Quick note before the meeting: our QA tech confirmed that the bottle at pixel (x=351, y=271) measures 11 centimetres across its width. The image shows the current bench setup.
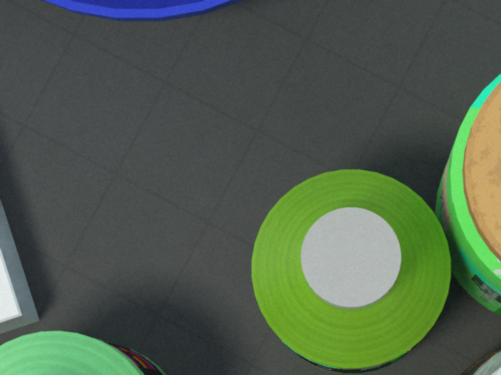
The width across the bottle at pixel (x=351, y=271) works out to 11 centimetres.
